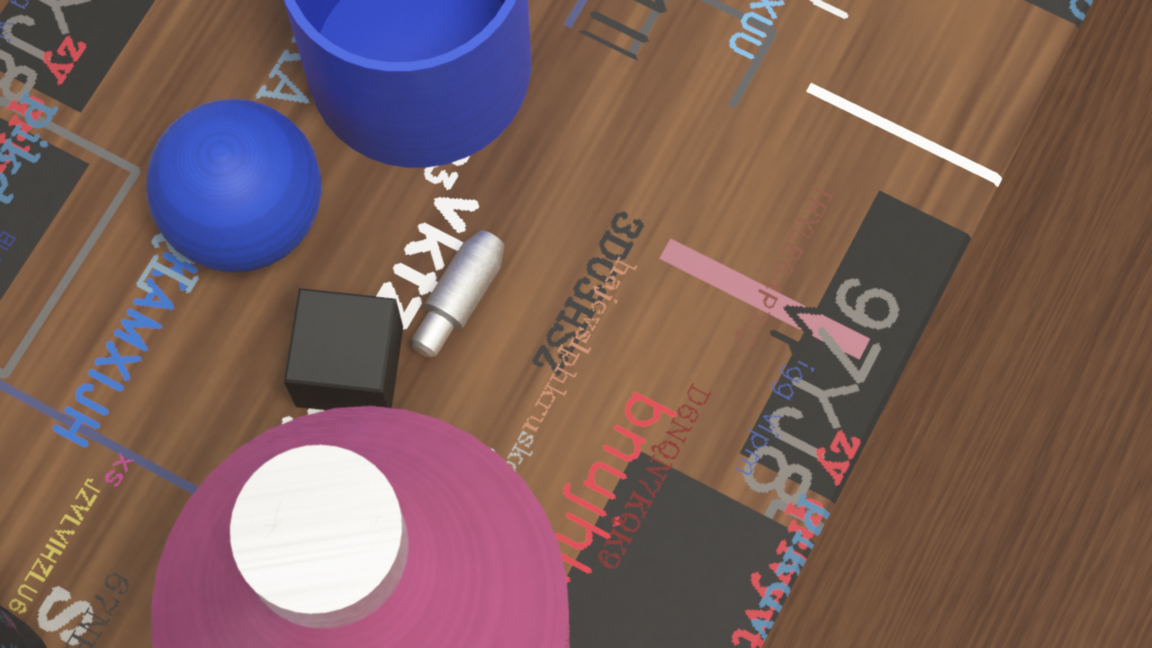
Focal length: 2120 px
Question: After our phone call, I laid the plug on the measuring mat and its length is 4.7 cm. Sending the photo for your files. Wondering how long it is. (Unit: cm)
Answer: 4.7 cm

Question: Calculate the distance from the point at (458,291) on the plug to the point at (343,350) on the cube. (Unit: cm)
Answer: 4.7 cm

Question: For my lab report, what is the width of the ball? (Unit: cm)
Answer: 5.6 cm

